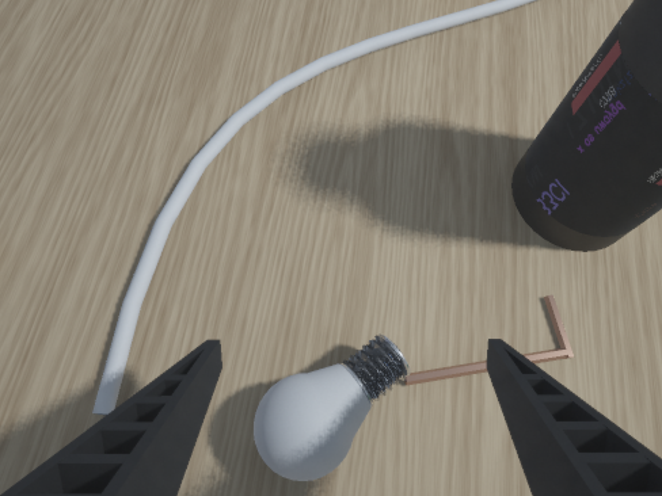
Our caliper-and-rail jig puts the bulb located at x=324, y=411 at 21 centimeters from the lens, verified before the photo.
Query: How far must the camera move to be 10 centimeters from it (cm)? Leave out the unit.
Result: 11
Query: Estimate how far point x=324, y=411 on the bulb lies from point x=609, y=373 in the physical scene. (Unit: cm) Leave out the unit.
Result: 15
